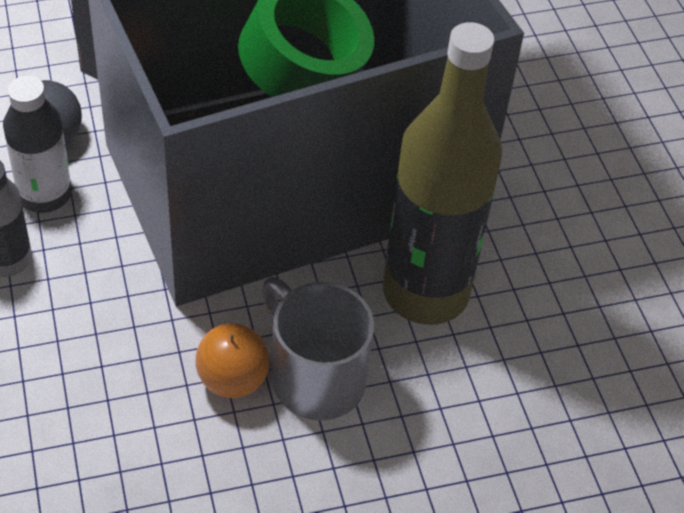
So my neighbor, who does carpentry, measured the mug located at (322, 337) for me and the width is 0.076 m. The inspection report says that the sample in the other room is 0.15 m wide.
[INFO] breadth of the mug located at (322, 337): 0.076 m.
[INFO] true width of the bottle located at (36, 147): 0.049 m.
